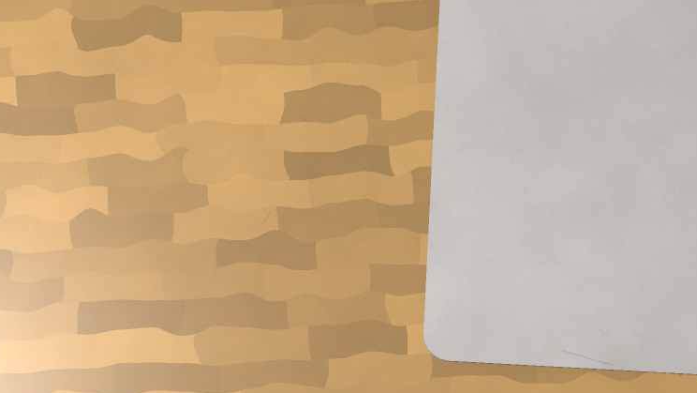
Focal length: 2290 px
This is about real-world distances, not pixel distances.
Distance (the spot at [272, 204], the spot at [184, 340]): 66 mm
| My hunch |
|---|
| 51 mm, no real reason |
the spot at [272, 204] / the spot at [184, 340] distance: 66 mm
